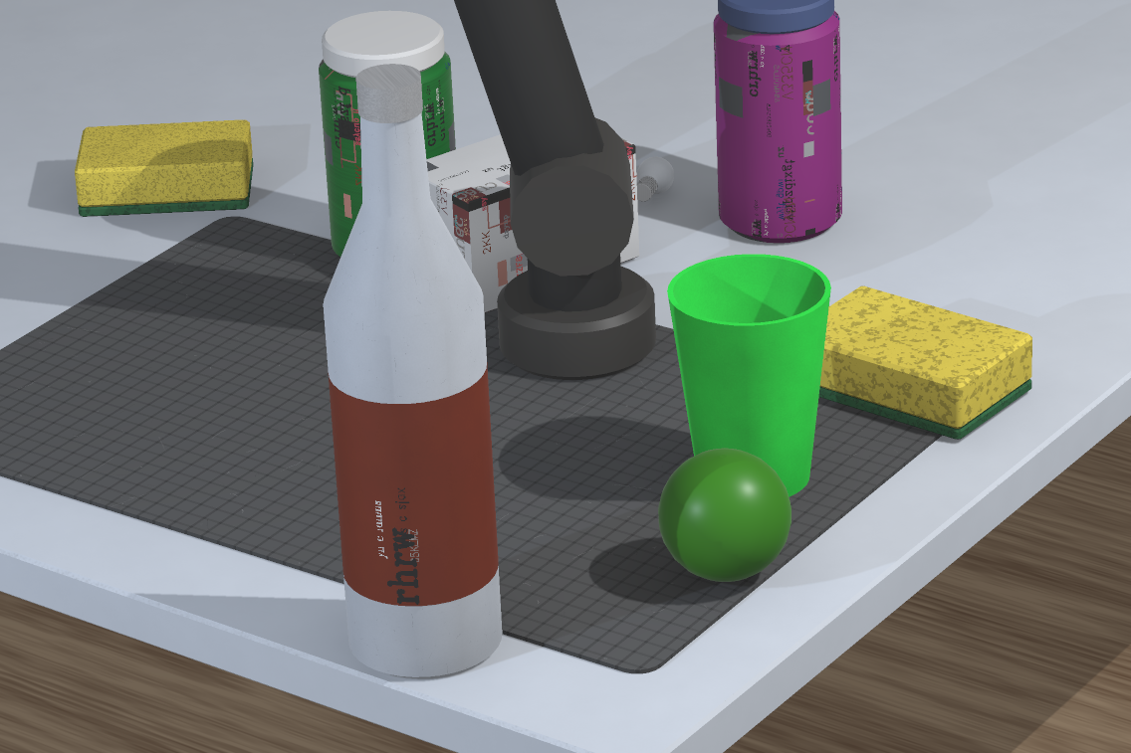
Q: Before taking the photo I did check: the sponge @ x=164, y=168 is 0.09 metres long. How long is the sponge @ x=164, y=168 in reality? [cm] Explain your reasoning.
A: Real size = 9.0 cm (given)
No estimate is needed, so the answer is 9.0 cm.
